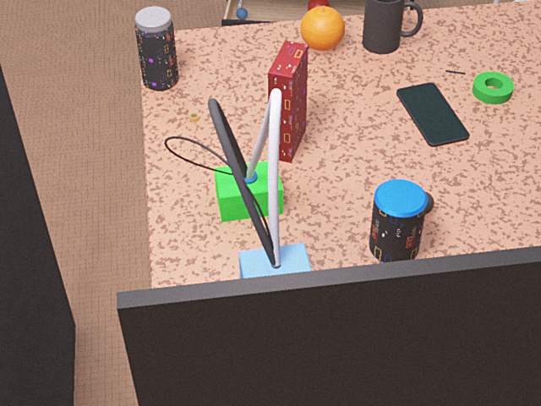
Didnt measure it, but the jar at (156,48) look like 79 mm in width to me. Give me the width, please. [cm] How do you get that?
Distance ≈ 148.5 cm
Edges: (138, 51), (175, 46)
Span in pixels = √((175 − 138)² + (51 − 46)²) = 37 px
Focal length ≈ 870 px
Actual span = distance × span in pixels / focal length = 148.5 × 37 / 870 = 6.3 cm
